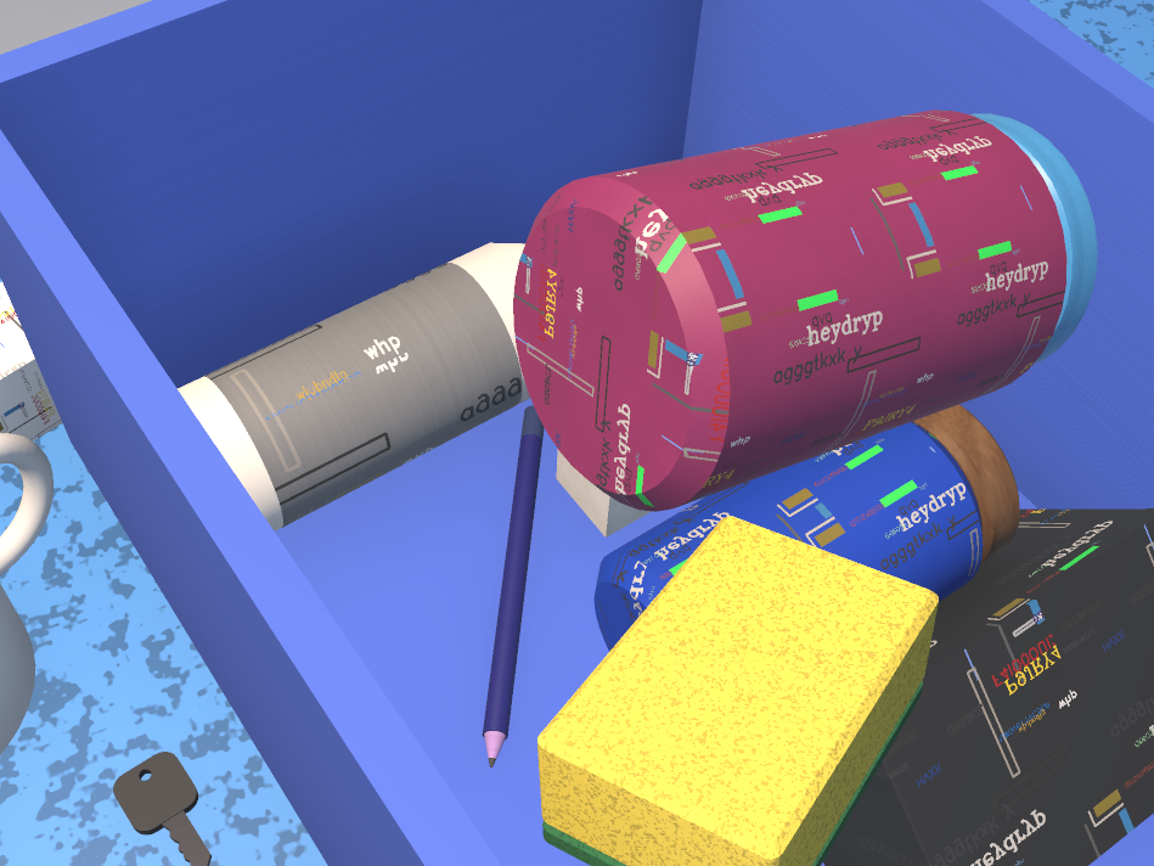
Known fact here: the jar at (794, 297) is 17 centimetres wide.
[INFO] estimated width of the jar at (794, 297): 17 centimetres
